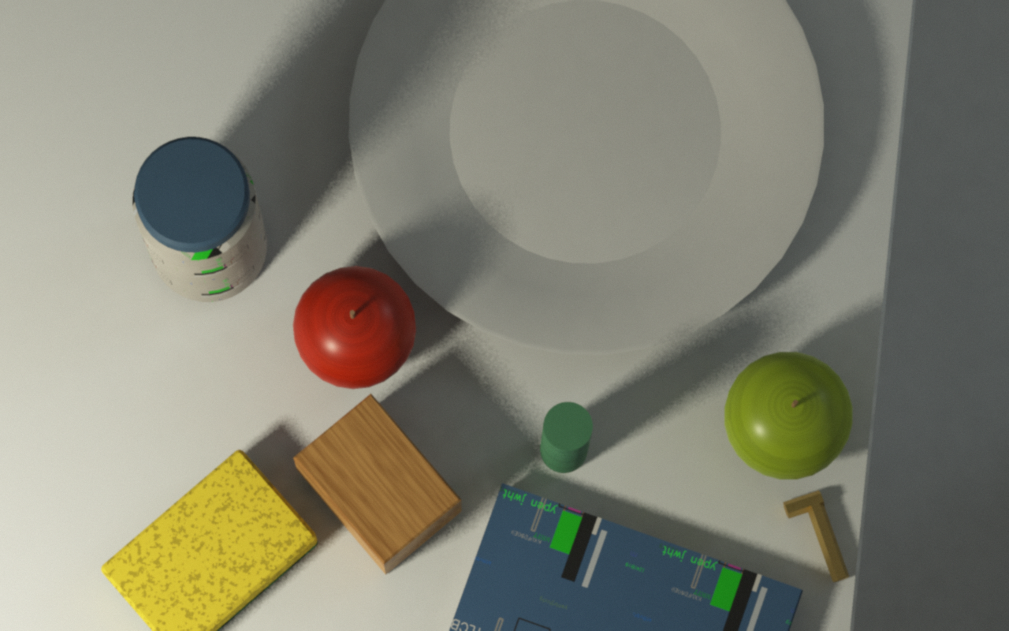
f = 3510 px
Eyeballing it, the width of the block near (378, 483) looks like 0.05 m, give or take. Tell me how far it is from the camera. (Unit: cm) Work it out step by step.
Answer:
Real size ≈ 5.5 cm
Opposite edges: (337, 517), (418, 449)
Size in pixels = √((418 - 337)² + (517 - 449)²) = 106 px
Depth = focal length × real size / size in pixels = 3510 × 5.5 / 106 = 182.1 cm
